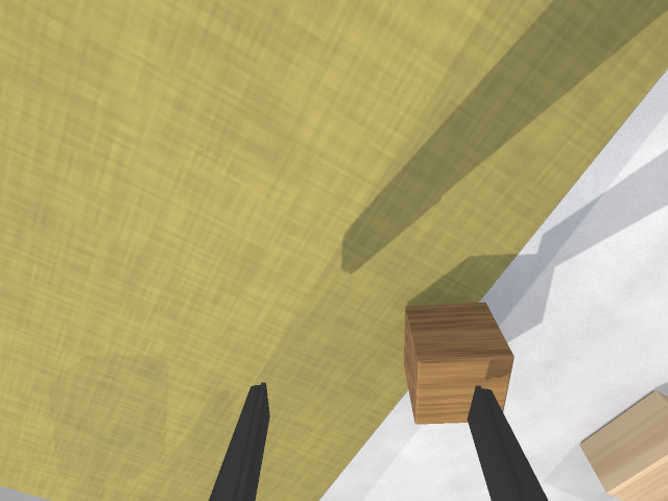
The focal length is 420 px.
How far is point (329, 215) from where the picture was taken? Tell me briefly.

0.152 metres from the camera.

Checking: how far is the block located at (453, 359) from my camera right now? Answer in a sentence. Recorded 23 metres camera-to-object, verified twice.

About 0.142 metres, going by the photo. Is 23 metres a typo?

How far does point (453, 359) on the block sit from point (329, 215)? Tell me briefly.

Just about 0.066 metres.

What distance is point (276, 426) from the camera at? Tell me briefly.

0.208 metres or so.

